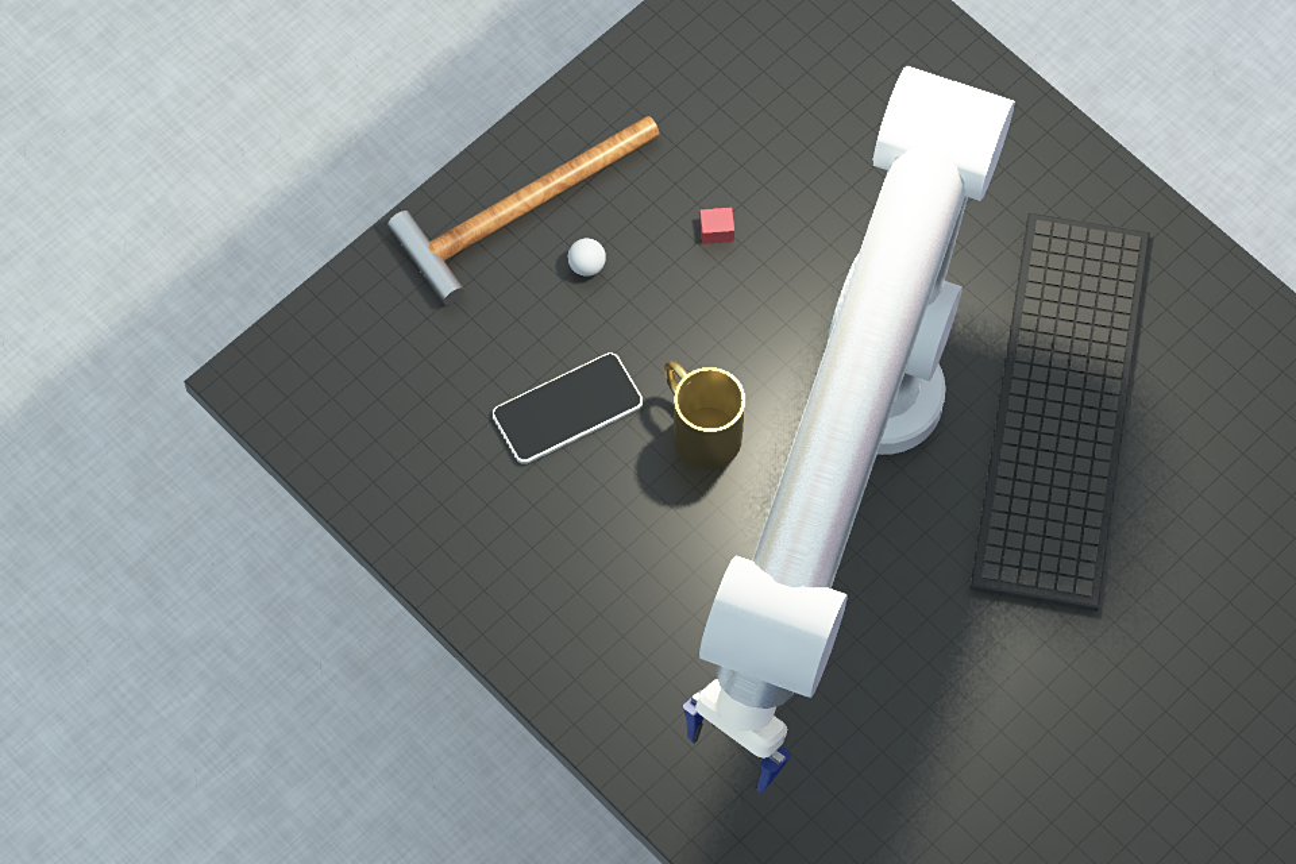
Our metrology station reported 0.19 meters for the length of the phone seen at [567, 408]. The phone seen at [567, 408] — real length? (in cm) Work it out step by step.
True size = 19.0 cm, as given
So the length is 19.0 cm.
